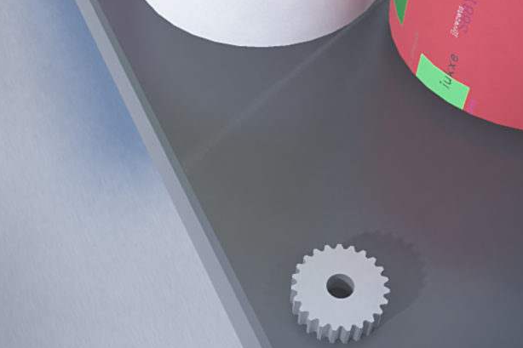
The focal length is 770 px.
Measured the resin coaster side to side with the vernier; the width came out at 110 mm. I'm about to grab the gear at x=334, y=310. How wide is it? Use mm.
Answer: 23
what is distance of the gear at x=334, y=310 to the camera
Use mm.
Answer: 186
